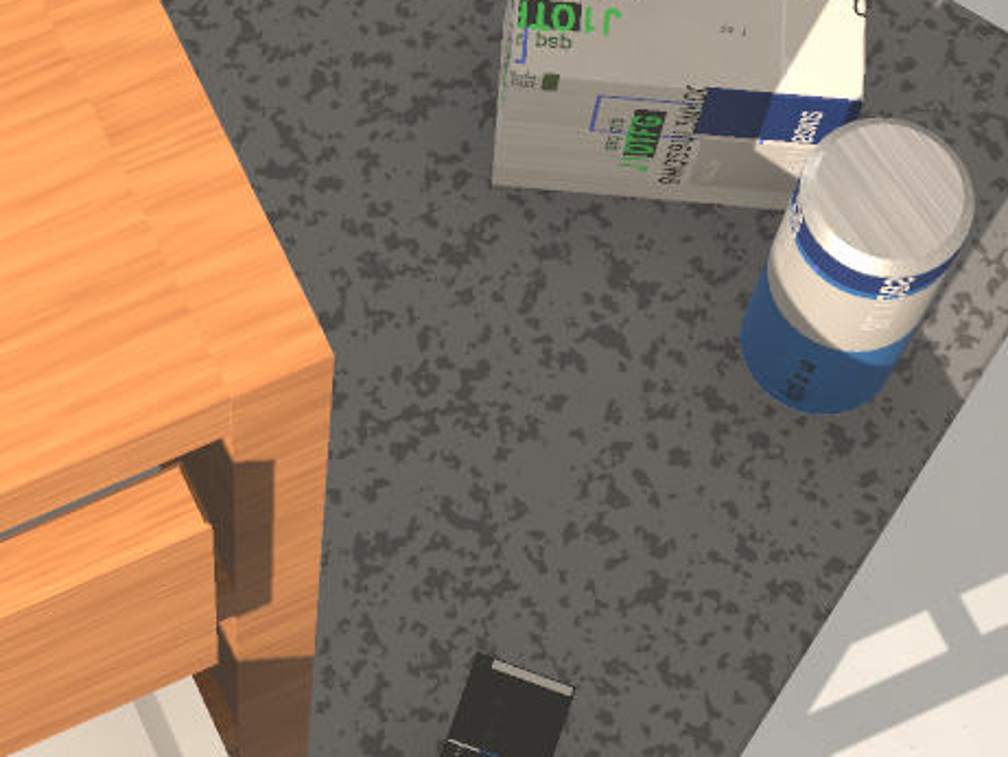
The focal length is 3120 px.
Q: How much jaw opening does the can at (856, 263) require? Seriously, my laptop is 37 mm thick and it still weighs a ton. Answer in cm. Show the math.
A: Depth ≈ 96.7 cm
Edge pixels: (779, 229), (928, 304)
Apparent span = √((928 - 779)² + (304 - 229)²) = 167 px
Actual span = depth · apparent span / focal length = 96.7 · 167 / 3120 = 5.2 cm
